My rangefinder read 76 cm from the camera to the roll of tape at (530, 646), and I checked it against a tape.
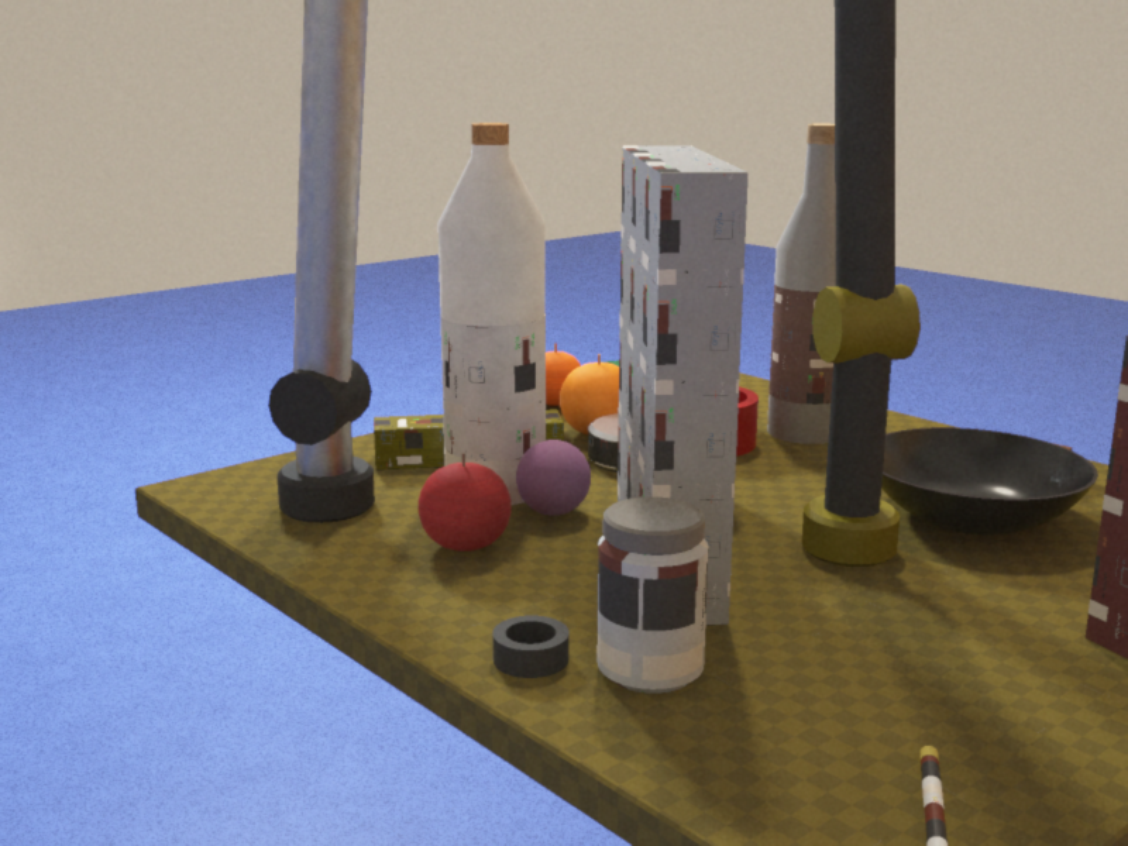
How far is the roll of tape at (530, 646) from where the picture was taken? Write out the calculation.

Depth: about 76.0 cm, as given
Answer: 76.0 cm
